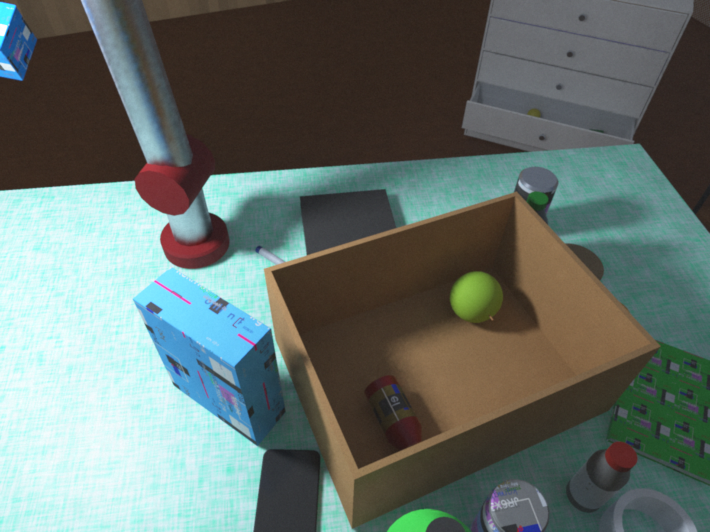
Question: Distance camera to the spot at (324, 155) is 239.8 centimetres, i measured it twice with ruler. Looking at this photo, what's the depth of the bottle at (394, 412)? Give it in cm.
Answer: Depth: 65.2 cm.

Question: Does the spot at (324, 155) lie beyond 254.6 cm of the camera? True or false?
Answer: False.

